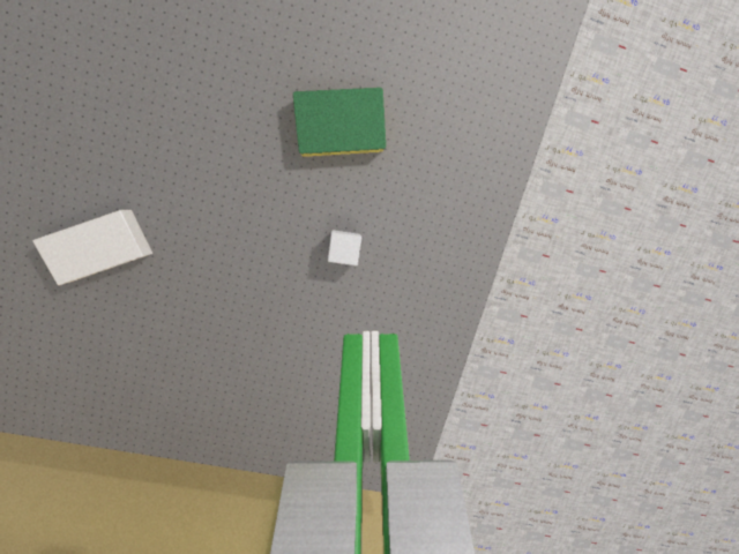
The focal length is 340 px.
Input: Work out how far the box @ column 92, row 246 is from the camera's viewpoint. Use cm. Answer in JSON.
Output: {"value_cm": 39.6}
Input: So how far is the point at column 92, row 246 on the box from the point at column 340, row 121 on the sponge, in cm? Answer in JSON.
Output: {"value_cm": 32.1}
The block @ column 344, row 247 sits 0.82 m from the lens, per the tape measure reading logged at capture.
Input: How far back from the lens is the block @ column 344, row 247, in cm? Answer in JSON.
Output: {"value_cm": 82}
